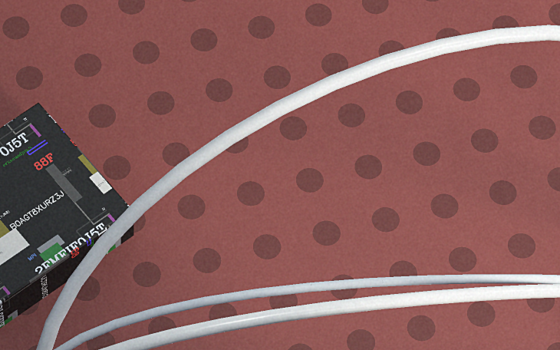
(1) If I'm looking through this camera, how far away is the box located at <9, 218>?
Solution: 4.2 ft.
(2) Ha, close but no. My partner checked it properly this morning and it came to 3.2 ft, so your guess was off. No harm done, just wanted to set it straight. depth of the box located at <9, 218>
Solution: 3.2 ft.
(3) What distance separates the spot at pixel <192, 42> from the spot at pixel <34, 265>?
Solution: 0.4 ft.
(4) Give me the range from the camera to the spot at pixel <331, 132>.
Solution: 3.3 ft.
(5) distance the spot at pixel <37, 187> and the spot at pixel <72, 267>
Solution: 0.1 ft.
